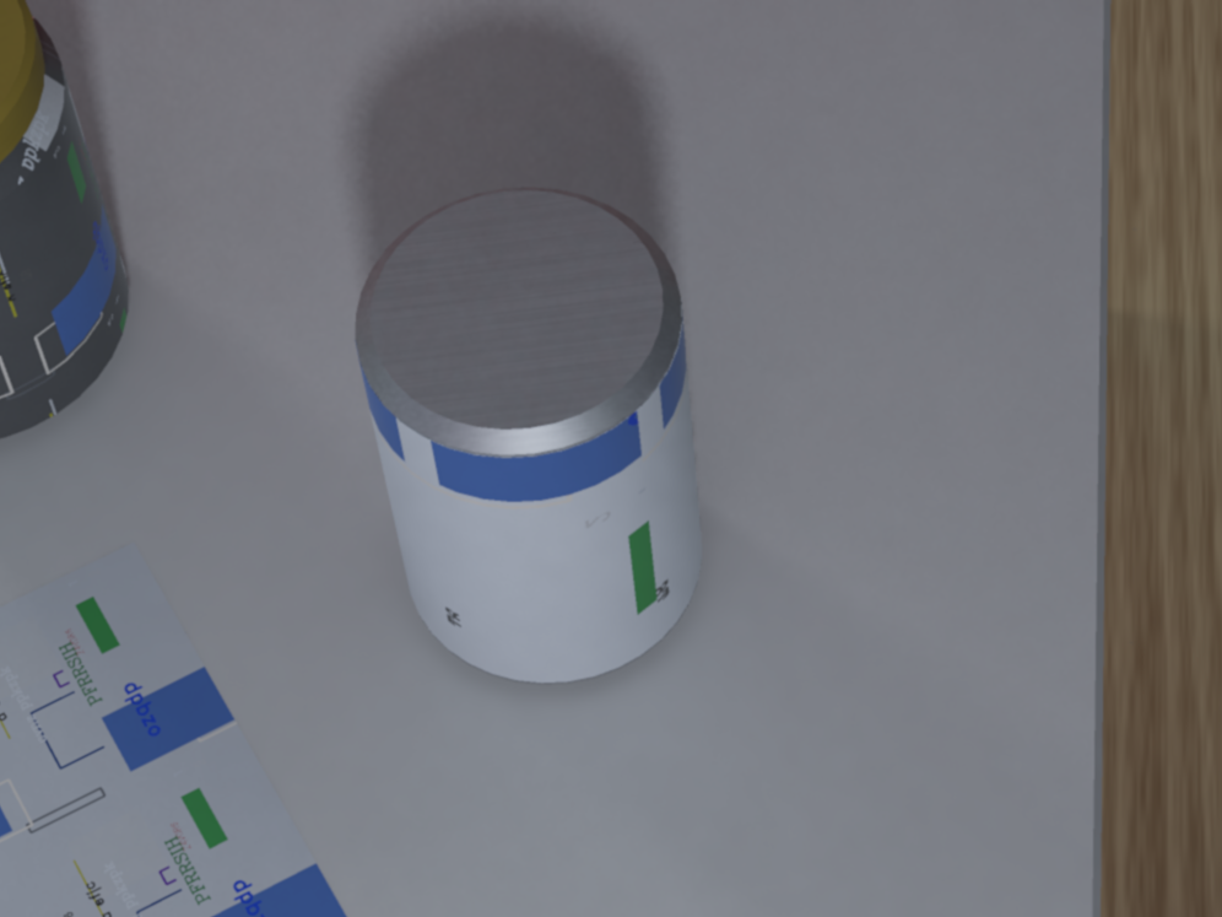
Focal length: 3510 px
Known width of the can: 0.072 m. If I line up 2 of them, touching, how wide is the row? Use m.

0.144

